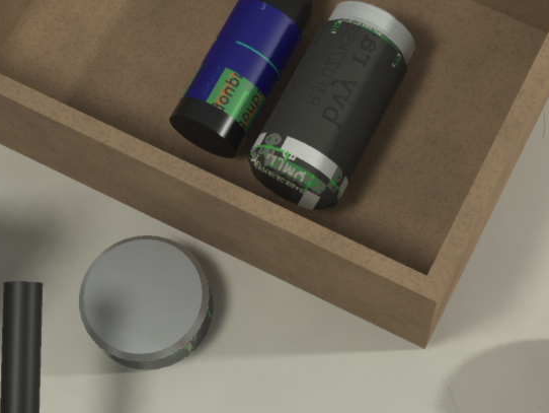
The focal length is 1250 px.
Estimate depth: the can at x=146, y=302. 81.1cm.
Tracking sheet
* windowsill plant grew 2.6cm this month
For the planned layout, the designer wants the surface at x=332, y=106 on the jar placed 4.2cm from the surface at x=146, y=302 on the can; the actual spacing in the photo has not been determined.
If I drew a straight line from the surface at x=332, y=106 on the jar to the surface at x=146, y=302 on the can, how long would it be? 17.6cm.
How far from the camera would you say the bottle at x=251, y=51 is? 84.6cm.
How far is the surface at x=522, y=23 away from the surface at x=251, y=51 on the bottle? 20.2cm.
